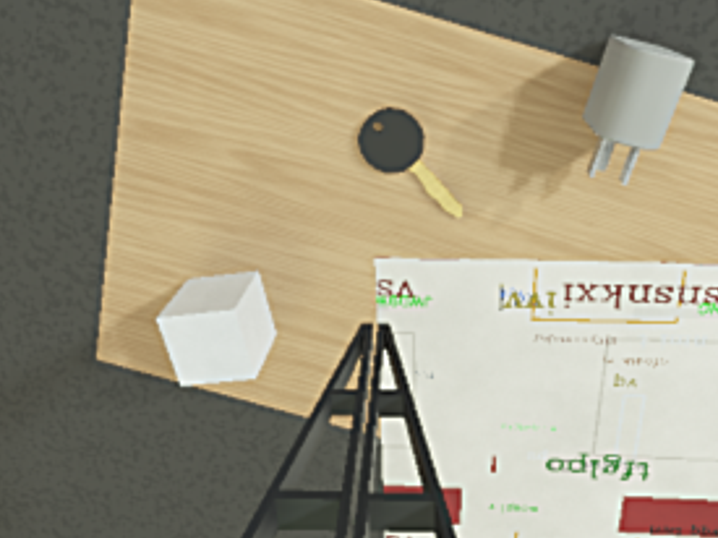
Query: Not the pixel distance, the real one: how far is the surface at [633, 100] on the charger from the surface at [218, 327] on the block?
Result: 7.3 inches
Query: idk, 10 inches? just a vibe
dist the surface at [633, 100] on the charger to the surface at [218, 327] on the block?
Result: 7.3 inches
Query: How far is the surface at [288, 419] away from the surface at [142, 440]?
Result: 3.3 inches
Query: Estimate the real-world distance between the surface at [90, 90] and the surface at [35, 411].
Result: 7.3 inches
